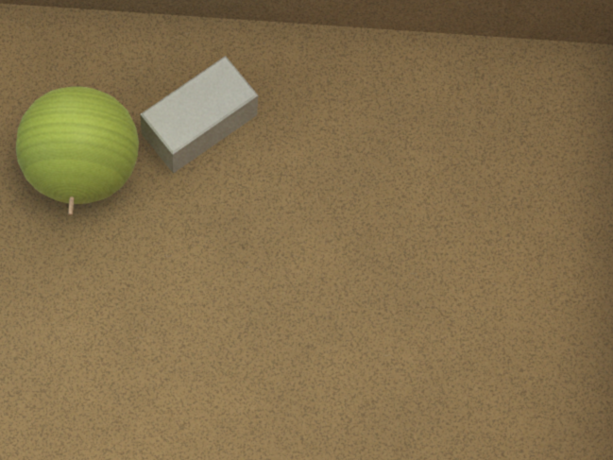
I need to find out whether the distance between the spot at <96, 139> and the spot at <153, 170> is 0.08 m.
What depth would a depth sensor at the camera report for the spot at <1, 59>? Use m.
about 1.45 m

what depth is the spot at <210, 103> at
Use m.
about 1.41 m

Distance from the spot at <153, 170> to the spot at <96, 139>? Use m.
about 0.07 m

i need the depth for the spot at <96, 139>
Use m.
about 1.36 m

